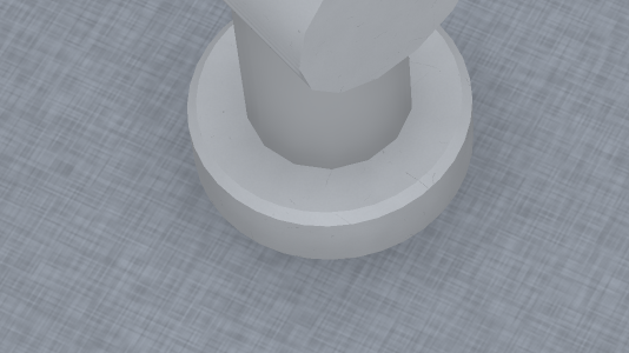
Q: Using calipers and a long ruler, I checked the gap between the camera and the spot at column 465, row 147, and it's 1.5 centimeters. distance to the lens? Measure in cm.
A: Roughly 129.6 centimeters. The 1.5 centimeters figure must have the wrong number or unit.
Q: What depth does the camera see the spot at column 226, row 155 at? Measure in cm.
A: 128.7 centimeters
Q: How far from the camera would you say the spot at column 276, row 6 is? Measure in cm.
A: 115.2 centimeters
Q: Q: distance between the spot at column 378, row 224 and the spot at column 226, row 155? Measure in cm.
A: 6.7 centimeters
